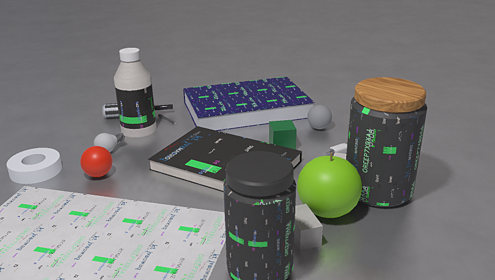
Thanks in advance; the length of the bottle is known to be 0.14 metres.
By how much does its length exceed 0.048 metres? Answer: That comes to 0.092 metres.
